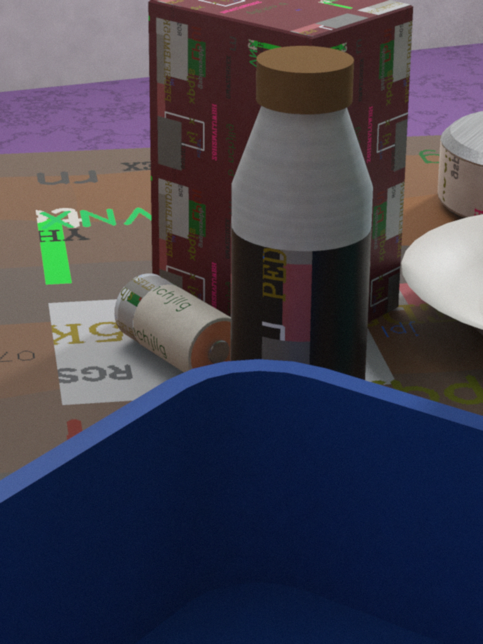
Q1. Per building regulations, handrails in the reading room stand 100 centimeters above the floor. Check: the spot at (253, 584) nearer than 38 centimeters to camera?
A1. No

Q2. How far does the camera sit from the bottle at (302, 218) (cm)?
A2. 53 centimeters

